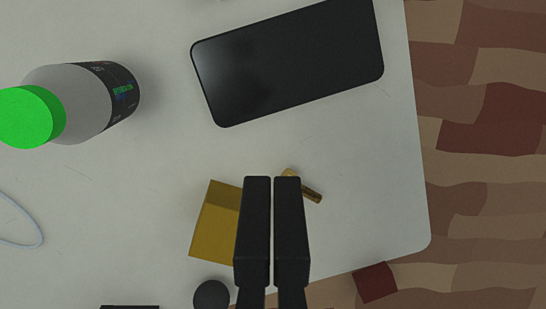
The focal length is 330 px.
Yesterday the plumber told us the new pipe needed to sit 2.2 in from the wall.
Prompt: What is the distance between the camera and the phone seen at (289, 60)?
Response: about 10.9 in

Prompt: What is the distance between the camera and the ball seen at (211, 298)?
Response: about 12.3 in

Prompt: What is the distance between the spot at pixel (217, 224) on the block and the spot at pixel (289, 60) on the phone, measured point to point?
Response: about 5.9 in

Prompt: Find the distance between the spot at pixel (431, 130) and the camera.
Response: about 12.5 in

